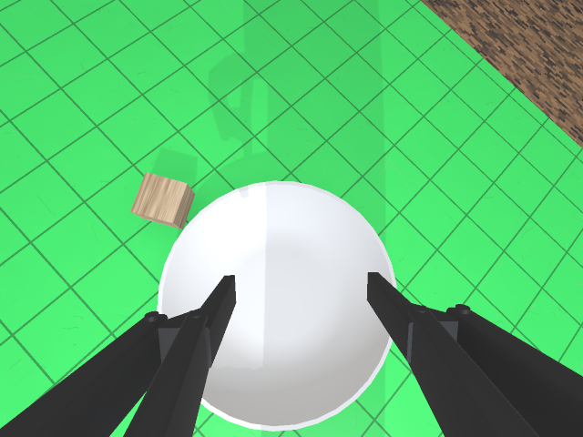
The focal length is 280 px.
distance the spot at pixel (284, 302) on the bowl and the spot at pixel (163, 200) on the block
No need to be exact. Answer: About 12 centimetres.
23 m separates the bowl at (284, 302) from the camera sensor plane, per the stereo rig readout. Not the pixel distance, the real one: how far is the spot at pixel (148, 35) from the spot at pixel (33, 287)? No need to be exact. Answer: About 24 centimetres.
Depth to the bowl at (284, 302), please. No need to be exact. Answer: Roughly 23 centimetres. The 23 m figure must have the wrong number or unit.
